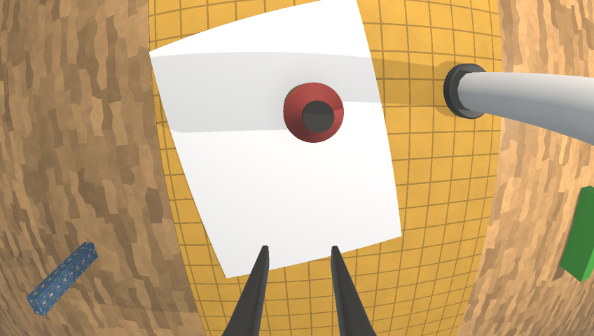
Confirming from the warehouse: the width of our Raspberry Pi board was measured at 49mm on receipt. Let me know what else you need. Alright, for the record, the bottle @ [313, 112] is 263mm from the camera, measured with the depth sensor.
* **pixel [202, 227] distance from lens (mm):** 449
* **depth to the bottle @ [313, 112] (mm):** 263
